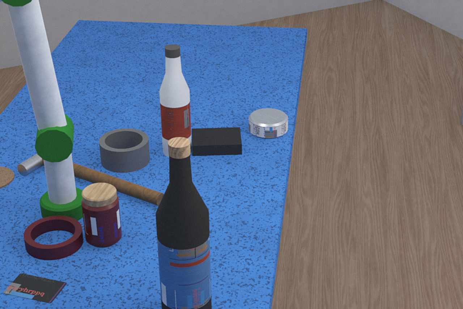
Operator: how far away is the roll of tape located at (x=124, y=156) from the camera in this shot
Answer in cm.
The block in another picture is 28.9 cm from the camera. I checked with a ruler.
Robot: 161.3 cm
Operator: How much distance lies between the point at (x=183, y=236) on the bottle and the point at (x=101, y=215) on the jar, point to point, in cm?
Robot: 27.7 cm
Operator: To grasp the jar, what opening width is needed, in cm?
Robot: 6.2 cm
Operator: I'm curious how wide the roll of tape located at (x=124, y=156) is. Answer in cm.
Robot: 9.7 cm
